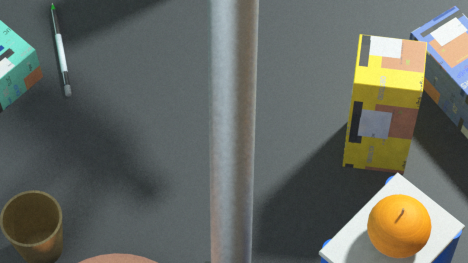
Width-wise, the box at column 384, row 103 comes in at 0.08m.
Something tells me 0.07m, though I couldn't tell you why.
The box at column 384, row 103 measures 0.08m across.
